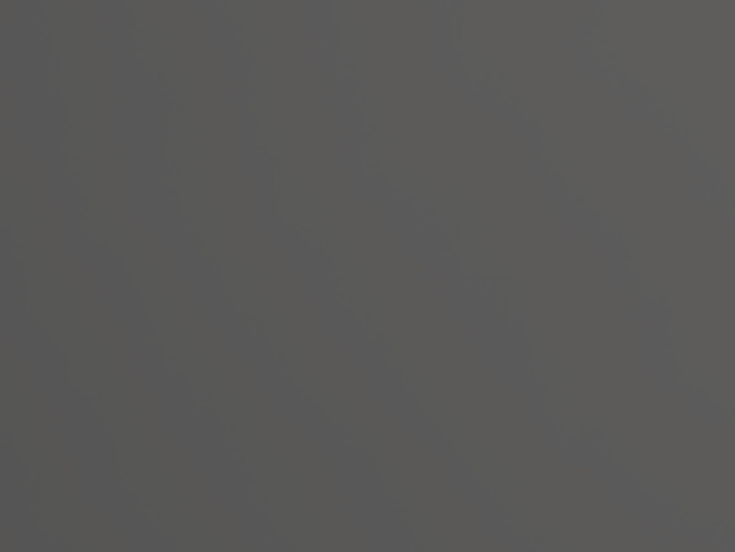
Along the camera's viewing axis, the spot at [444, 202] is 178 millimeters out.
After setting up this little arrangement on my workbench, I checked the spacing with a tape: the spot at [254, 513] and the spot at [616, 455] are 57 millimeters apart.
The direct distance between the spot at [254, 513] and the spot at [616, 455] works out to 57 millimeters.
